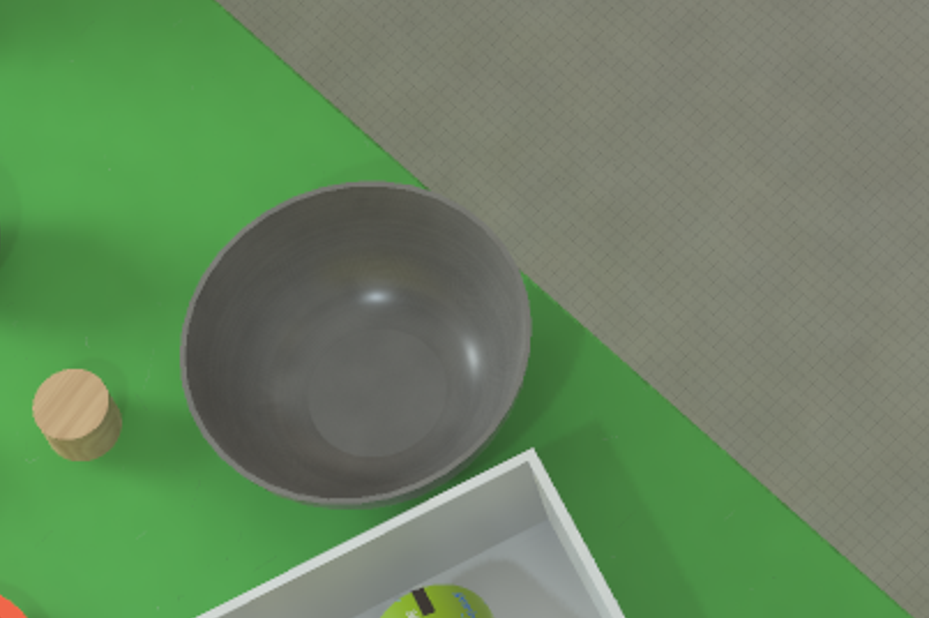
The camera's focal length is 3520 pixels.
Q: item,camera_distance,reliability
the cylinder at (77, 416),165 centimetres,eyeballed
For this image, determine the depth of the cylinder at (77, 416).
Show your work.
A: Actual size ~ 3.8 cm
Endpoints: (47, 435), (108, 394)
Size in the image = sqrt((108 - 47)**2 + (435 - 394)**2) = 73 px
Depth = focal length * actual size / size in the image = 3520 * 3.8 / 73 = 183.2 cm
